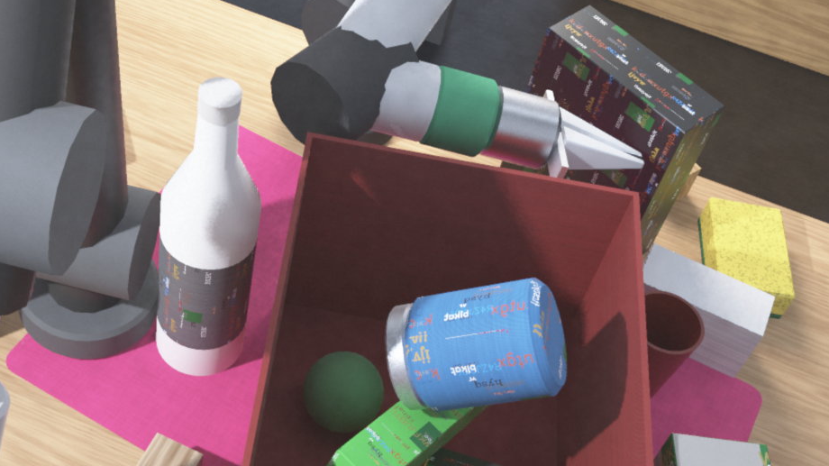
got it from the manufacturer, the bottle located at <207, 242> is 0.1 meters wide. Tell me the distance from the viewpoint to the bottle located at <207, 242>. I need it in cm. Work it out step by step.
True span ≈ 10.0 cm (from the question)
Edge pixels: (161, 224), (258, 228)
Apparent span = √((258 − 161)² + (228 − 224)²) = 97 px
Focal length ≈ 1220 px
Depth = focal length × true span ÷ apparent span = 1220 × 10.0 ÷ 97 = 125.8 cm
